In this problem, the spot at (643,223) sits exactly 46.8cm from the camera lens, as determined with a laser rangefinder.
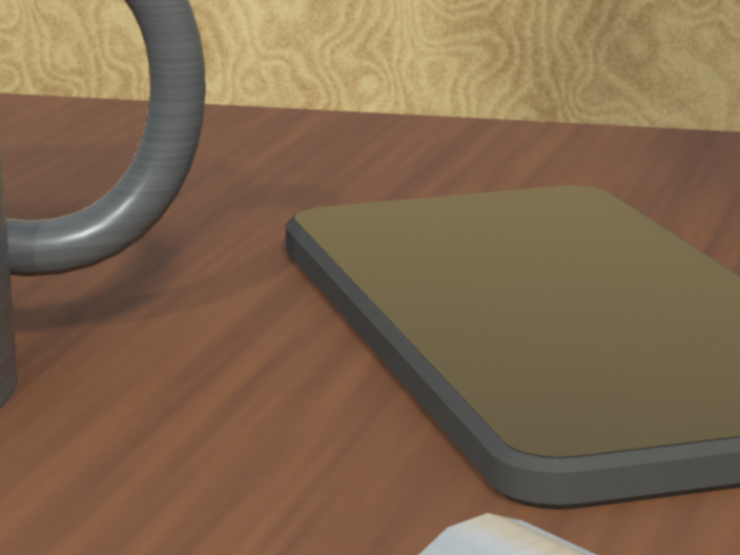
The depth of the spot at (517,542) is 25.6cm.
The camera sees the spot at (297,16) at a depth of 91.1cm.
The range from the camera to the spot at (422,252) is 44.8cm.
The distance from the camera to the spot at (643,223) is 46.8cm.
